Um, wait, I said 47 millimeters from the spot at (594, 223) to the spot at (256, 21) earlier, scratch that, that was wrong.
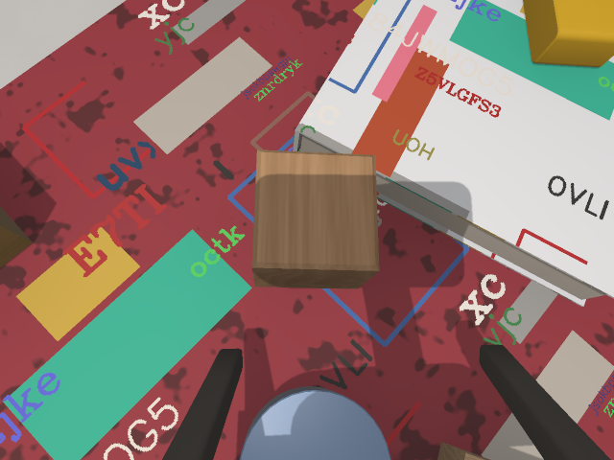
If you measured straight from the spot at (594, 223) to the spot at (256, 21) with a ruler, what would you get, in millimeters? Taking depth into account, the spot at (594, 223) and the spot at (256, 21) are 155 millimeters apart.
